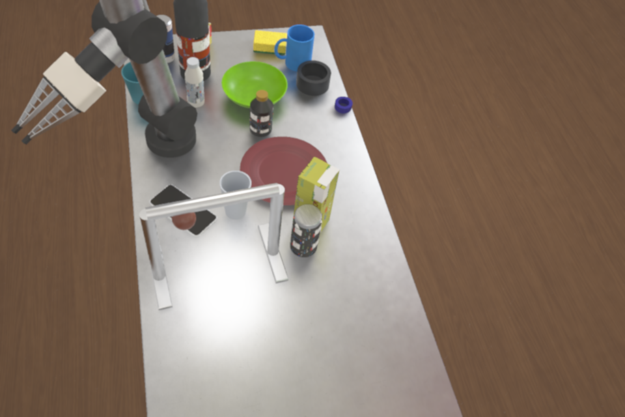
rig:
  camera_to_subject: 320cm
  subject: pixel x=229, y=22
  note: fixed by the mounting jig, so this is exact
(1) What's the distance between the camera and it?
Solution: 320cm
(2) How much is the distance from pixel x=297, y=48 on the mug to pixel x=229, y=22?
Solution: 165.3cm
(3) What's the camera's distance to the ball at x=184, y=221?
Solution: 115.3cm
